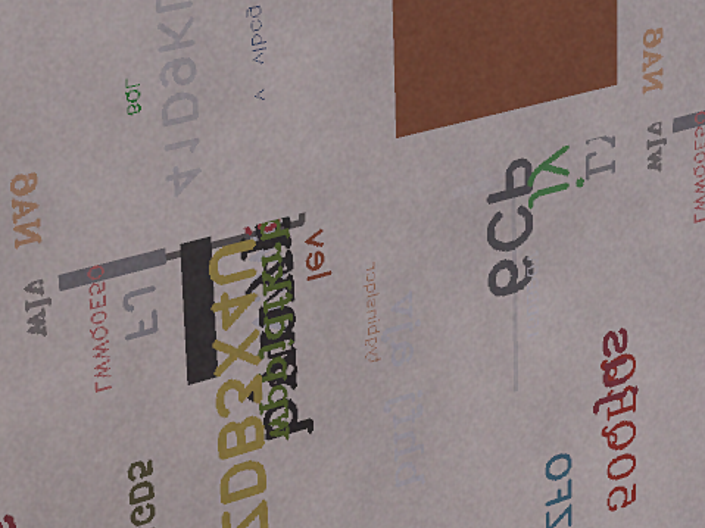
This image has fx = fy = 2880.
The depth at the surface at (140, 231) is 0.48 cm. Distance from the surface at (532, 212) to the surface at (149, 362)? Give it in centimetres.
About 6.8 cm.
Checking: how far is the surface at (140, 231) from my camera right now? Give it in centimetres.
That 0.48 cm doesn't fit this picture. I'd estimate 38.5 cm.
